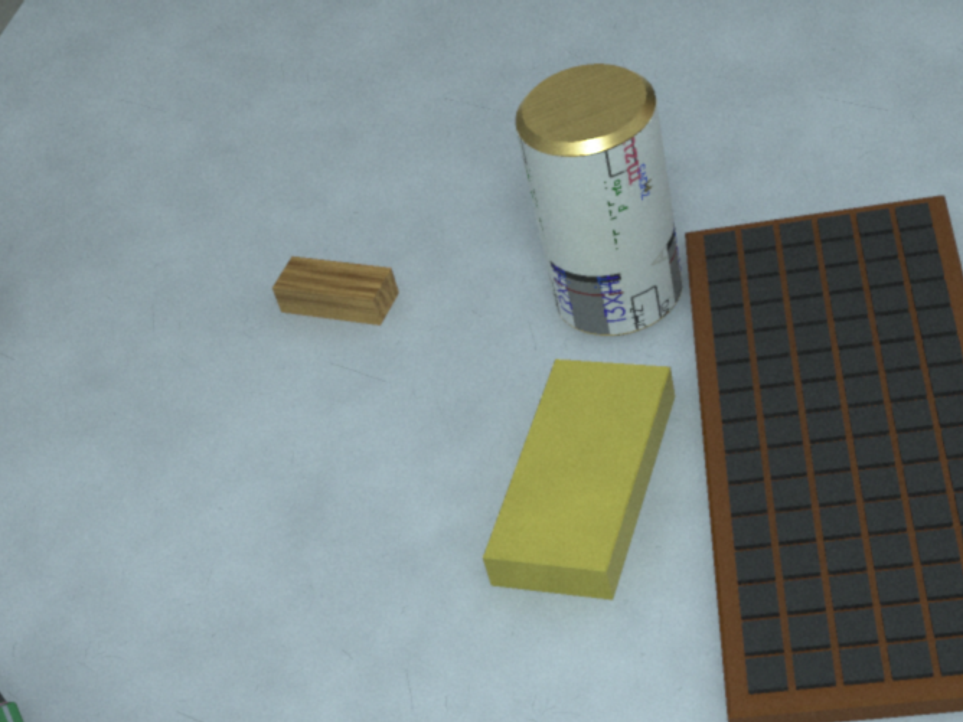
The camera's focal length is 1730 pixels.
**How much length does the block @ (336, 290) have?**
6.5 cm

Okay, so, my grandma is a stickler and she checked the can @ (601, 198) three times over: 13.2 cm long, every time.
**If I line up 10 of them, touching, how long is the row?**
132 cm

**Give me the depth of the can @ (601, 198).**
80.3 cm

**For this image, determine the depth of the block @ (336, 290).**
91.5 cm

